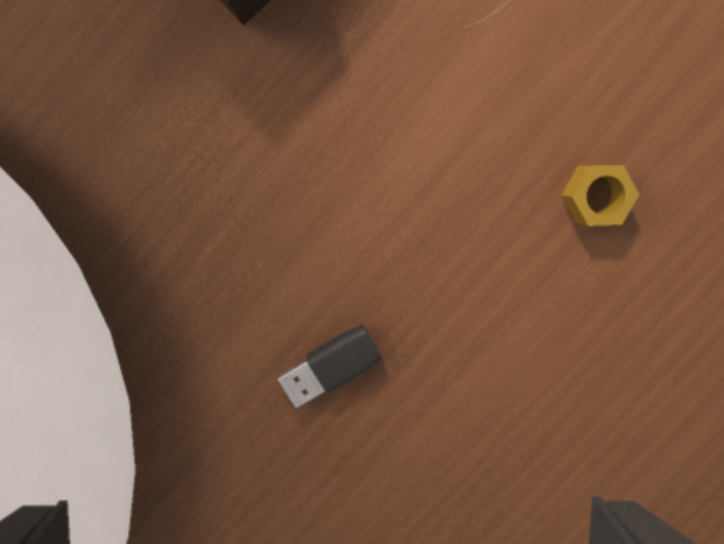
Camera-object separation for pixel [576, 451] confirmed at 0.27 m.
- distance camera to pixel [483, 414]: 0.27 m
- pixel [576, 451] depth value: 0.27 m
